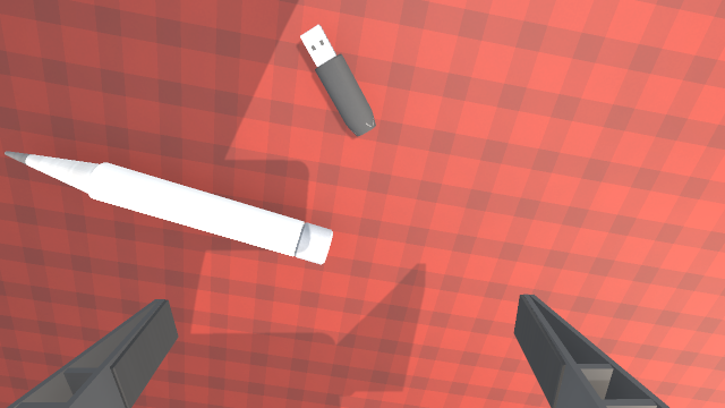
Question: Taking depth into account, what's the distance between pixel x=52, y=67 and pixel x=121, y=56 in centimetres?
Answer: approx 2.9 cm

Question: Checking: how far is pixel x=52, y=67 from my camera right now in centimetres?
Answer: About 14.8 cm.

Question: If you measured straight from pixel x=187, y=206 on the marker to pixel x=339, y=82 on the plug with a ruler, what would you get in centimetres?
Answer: It comes to 8 cm.

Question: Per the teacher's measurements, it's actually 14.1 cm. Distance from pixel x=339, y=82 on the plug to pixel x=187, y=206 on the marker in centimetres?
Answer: It comes to 14.1 cm.

